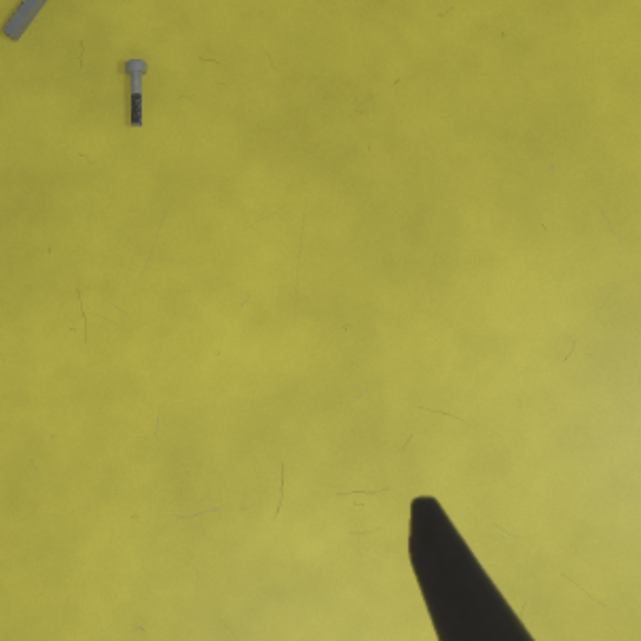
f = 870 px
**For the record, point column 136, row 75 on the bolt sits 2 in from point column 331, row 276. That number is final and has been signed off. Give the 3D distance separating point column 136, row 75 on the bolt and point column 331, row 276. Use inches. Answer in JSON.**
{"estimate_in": 2}

